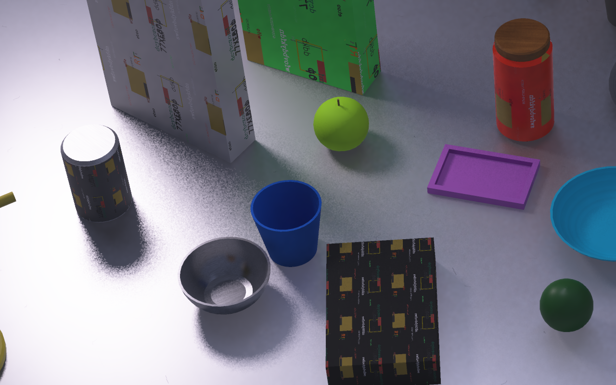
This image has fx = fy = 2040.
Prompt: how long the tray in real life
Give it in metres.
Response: 0.13

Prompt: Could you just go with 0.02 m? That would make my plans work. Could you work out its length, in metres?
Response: 0.13

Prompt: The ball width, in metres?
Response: 0.06

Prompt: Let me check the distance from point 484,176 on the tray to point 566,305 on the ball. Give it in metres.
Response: 0.29

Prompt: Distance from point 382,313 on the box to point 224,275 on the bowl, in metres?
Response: 0.23

